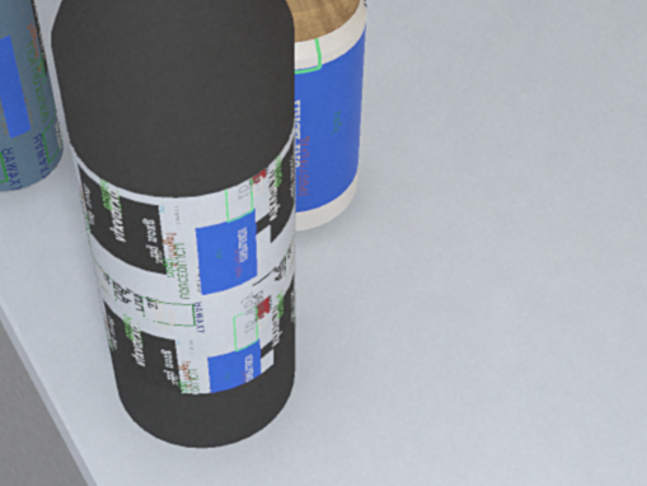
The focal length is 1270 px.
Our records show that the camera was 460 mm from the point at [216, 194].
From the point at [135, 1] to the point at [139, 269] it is 122 mm.
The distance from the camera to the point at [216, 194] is 460 mm.
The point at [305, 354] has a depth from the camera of 624 mm.
